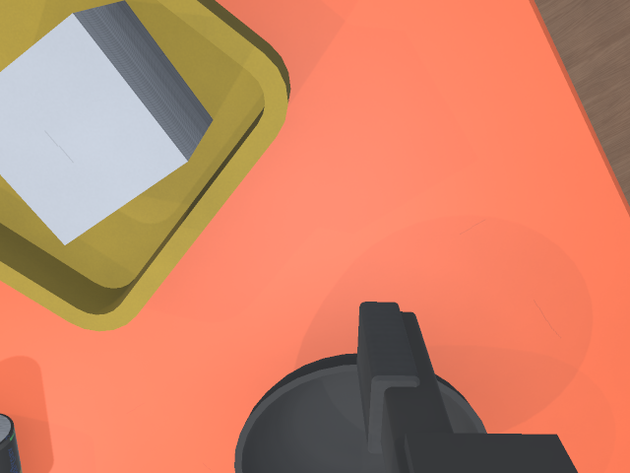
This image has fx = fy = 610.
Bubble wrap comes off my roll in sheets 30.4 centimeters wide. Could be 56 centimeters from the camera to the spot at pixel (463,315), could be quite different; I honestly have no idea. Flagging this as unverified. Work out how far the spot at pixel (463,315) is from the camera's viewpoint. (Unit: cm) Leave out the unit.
25.9
